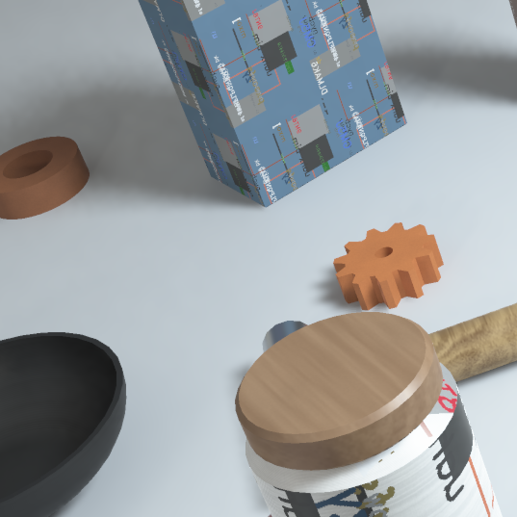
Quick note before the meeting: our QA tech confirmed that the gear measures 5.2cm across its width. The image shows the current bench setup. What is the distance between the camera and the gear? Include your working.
True size = 5.2 cm (from the question)
Edges: (339, 282), (438, 250)
Apparent size = sqrt((438 - 339)^2 + (282 - 250)^2) = 104 px
Focal length: about 1770 px
Depth = focal length * true size / apparent size = 1770 * 5.2 / 104 = 88.5 cm
